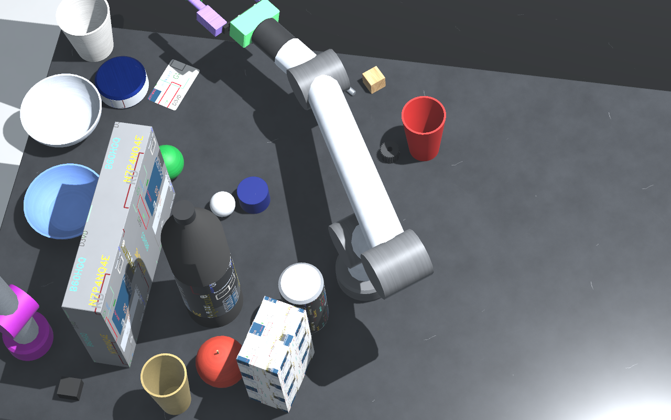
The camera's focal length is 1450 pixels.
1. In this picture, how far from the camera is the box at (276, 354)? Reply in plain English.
The box at (276, 354) sits about 1.99 m away.
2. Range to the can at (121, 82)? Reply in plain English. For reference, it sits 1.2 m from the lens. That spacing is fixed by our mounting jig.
According to the information above, 1.2 m.
